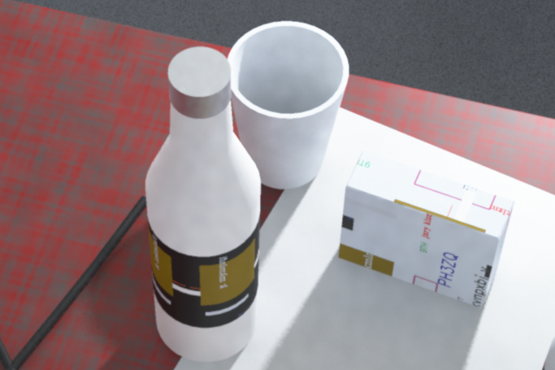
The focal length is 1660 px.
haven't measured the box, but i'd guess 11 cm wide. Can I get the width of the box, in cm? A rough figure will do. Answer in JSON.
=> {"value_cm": 9}
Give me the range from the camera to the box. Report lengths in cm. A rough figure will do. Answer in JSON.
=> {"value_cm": 94}
